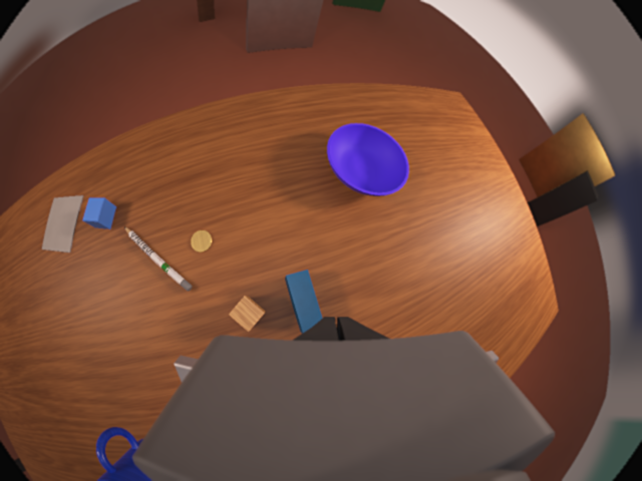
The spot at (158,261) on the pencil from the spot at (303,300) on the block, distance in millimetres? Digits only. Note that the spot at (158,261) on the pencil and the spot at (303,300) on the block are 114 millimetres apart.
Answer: 114
